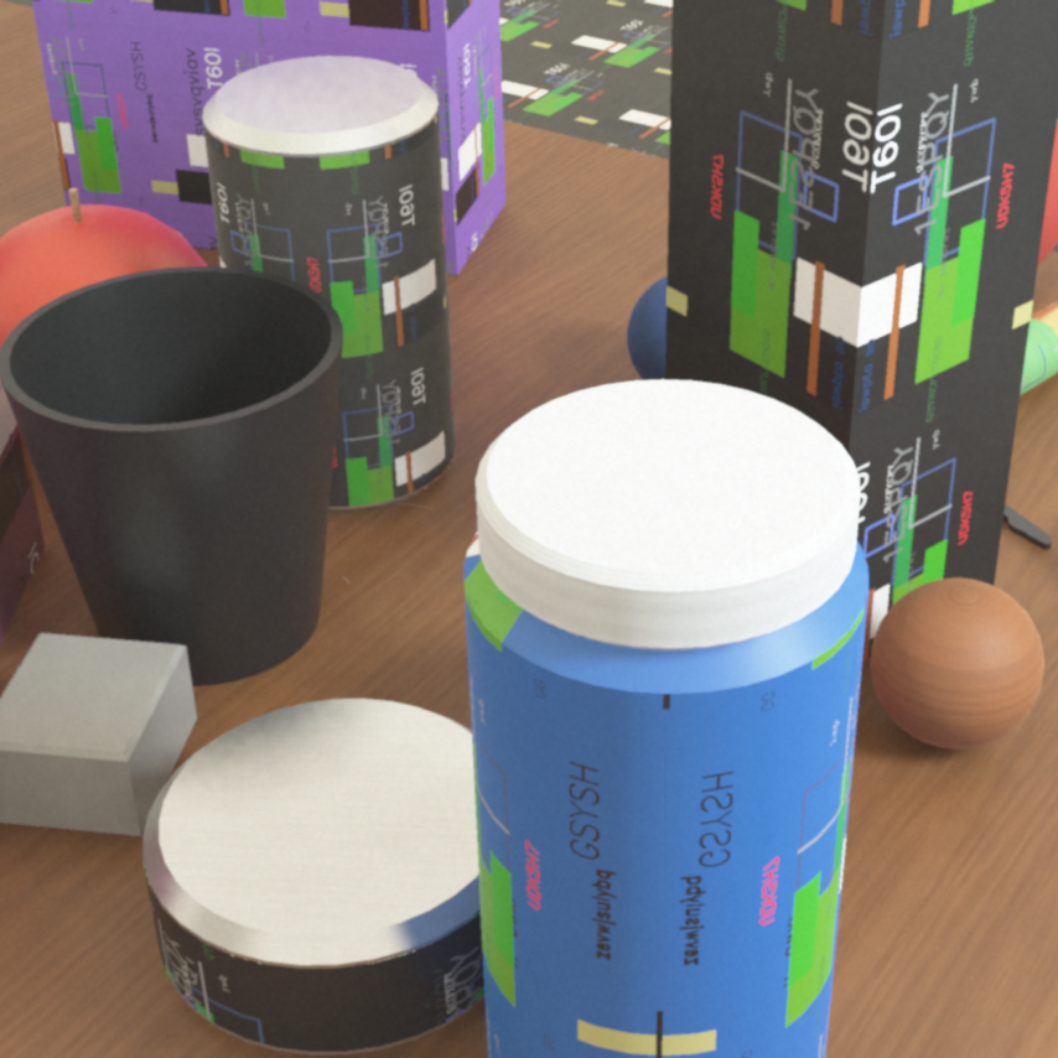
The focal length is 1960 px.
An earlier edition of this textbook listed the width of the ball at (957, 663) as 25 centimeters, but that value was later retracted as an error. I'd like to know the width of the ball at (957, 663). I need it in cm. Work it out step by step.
Distance from the camera ≈ 48.1 cm
Edges: (895, 602), (1018, 724)
Span in pixels = √((1018 - 895)² + (724 - 602)²) = 173 px
Physical span = distance from the camera × span in pixels / focal length = 48.1 × 173 / 1960 = 4.2 cm
